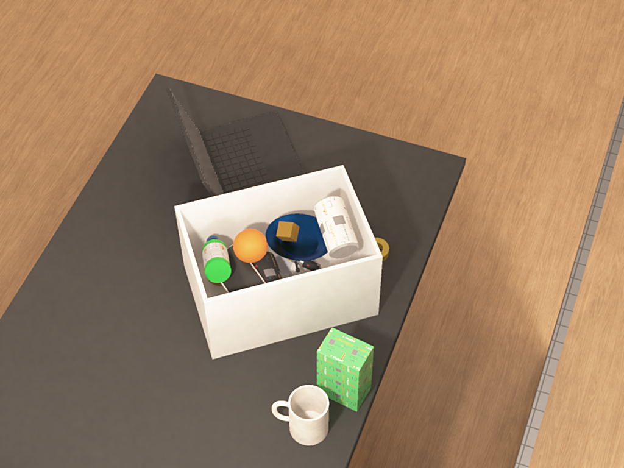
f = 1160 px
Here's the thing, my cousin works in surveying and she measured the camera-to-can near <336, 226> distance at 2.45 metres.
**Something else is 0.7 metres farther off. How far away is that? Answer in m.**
3.15 metres

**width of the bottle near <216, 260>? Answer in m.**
about 0.05 metres

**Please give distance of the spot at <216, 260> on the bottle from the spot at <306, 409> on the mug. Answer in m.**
about 0.36 metres

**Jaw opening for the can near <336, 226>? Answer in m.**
about 0.06 metres

